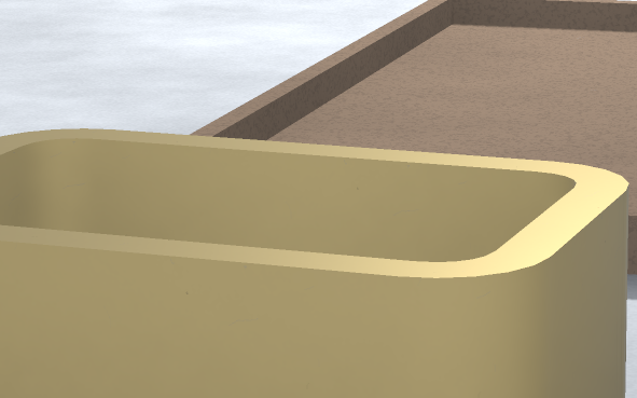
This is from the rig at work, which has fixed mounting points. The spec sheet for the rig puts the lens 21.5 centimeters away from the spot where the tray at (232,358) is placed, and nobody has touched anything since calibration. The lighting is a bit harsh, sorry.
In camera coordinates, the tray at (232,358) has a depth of 21.5 centimeters.
